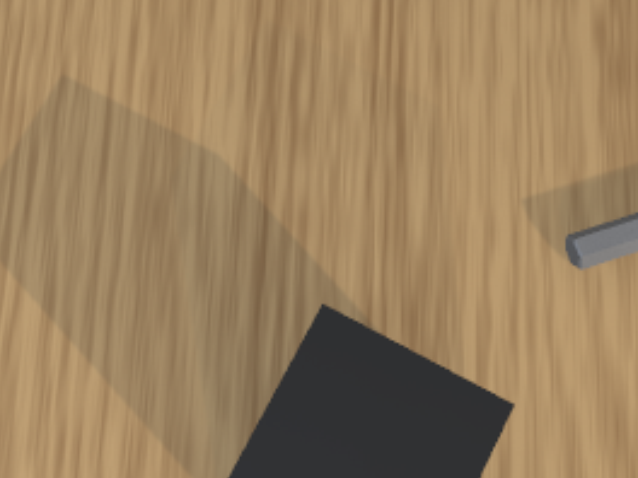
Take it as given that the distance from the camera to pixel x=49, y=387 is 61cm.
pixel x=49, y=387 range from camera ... 61cm.
